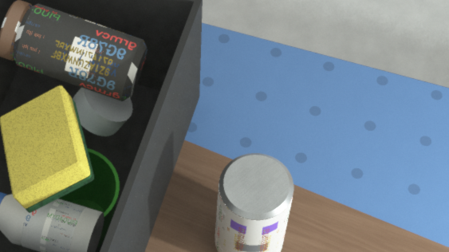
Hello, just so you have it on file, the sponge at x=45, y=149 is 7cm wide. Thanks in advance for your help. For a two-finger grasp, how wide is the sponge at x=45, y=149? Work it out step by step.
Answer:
True size = 7.0 cm, as given
Answer: 7.0 cm
